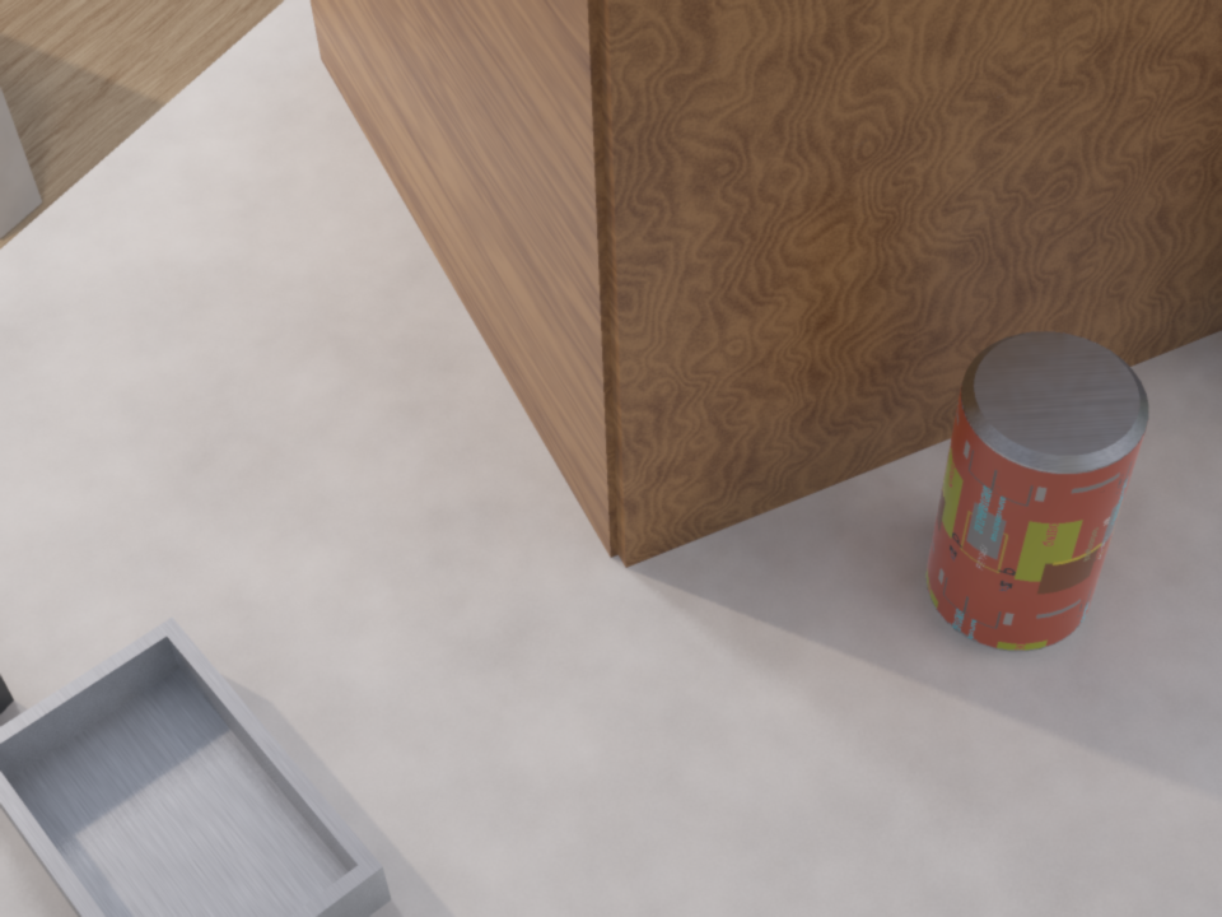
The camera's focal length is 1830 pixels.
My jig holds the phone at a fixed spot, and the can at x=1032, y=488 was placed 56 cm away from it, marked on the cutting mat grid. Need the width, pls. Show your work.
Distance from the camera ≈ 56.0 cm, as given
Opposite edges: (945, 464), (1117, 517)
Span in the image = √((1117 - 945)² + (517 - 464)²) = 180 px
Physical span = distance from the camera · span in the image / focal length = 56.0 · 180 / 1830 = 5.5 cm
